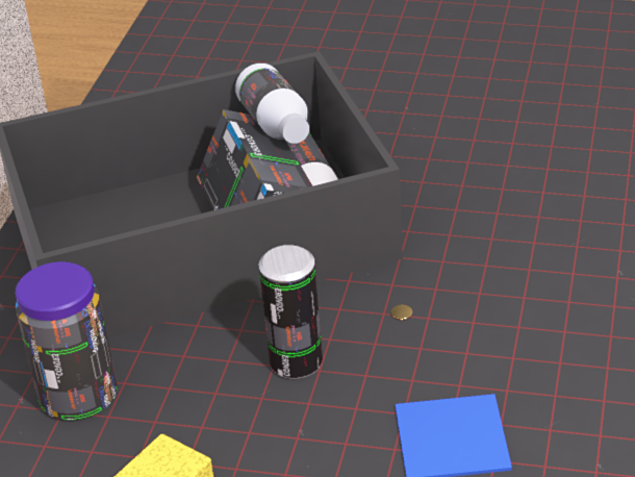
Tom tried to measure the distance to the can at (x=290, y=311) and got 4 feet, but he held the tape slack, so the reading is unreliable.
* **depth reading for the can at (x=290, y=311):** 5 feet
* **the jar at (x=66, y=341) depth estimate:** 5 feet
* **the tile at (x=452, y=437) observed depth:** 5 feet
